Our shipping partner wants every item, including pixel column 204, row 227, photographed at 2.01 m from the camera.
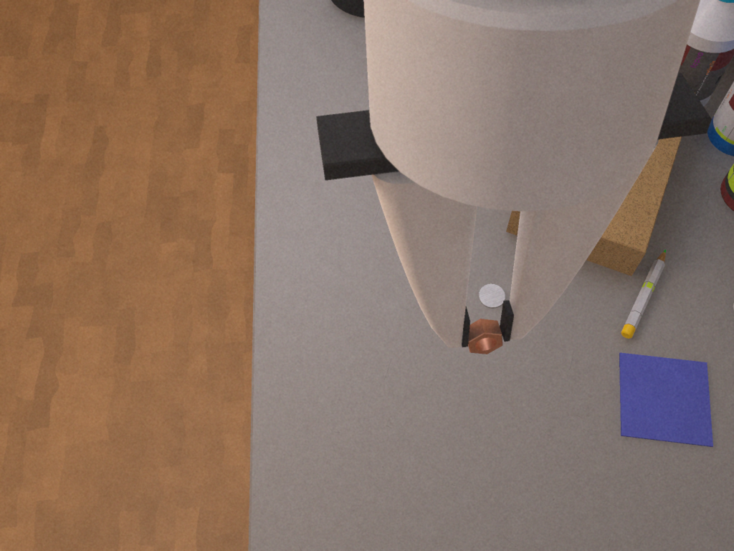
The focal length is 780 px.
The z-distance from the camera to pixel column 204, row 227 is 1.56 m.
